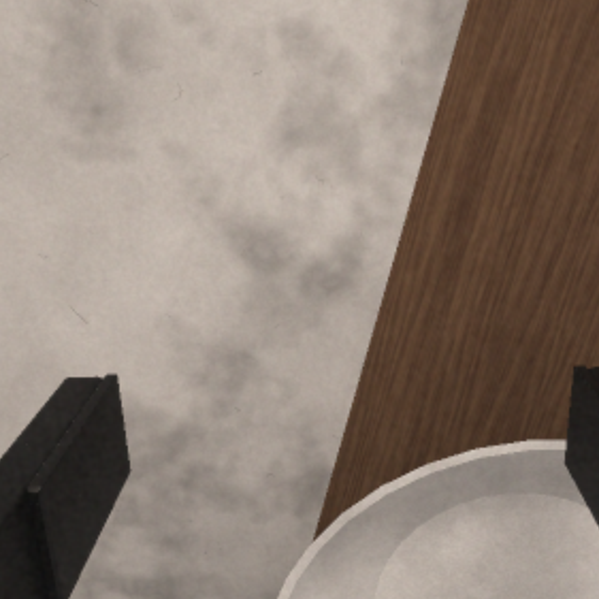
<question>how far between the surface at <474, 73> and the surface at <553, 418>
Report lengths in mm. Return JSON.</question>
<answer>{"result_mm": 106}</answer>
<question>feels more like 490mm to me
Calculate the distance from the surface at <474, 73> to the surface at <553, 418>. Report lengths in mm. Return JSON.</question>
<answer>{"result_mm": 106}</answer>
